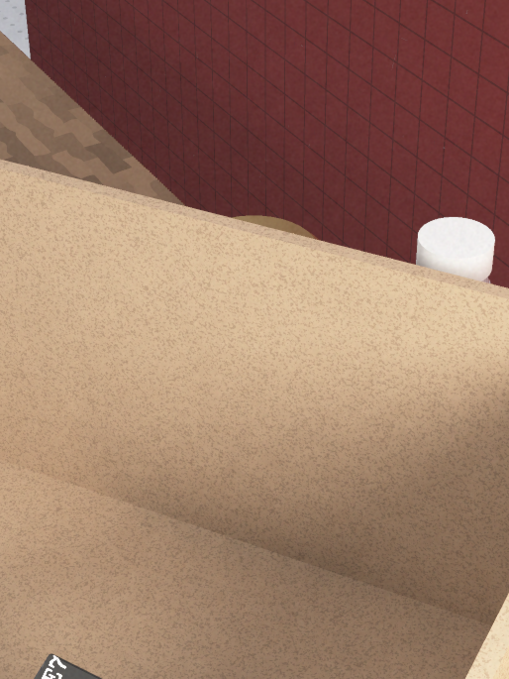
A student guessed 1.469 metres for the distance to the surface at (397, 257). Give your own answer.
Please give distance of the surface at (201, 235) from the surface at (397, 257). About 0.503 metres.
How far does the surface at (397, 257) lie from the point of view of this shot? About 1.113 metres.
